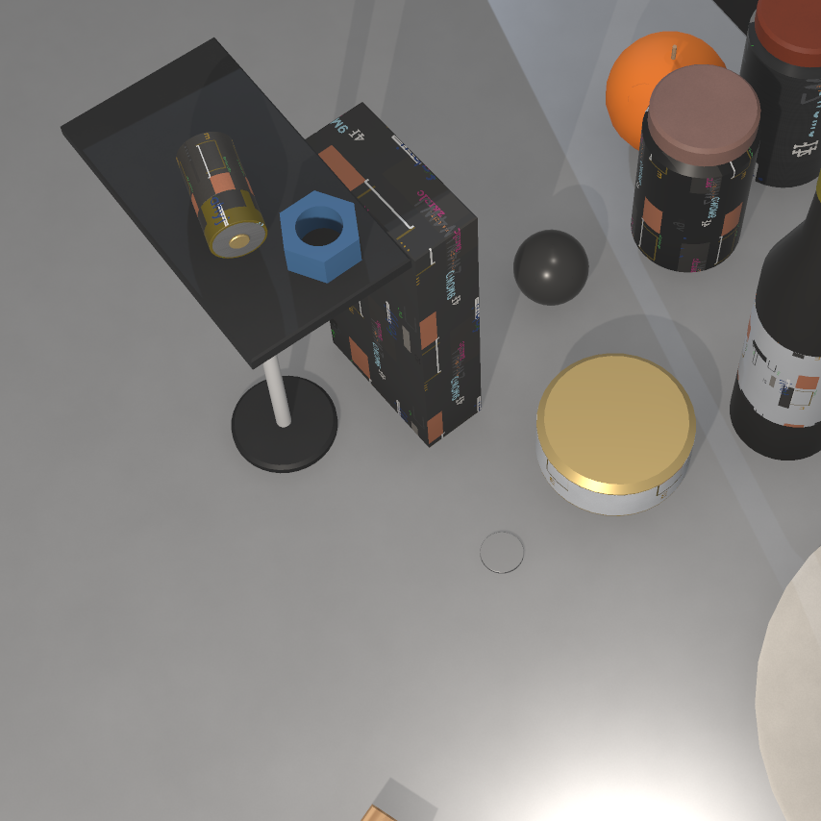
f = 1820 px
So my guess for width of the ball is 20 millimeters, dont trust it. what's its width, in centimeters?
The physical width of the ball comes out to 4.2 cm.
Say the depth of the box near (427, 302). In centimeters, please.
Measured from the camera, the box near (427, 302) is 87 cm away.
